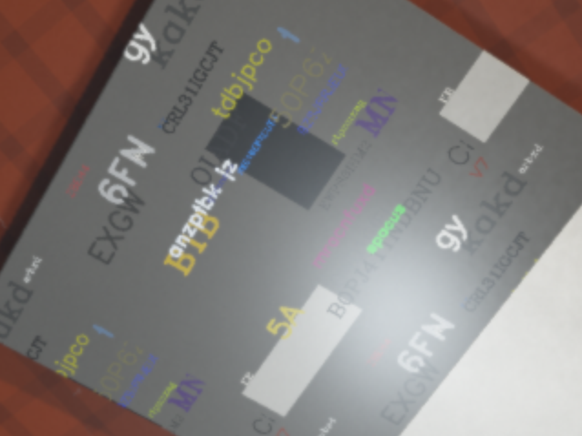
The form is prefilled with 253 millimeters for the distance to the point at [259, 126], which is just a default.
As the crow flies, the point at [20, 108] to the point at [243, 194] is 105 millimeters.
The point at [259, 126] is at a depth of 333 millimeters.
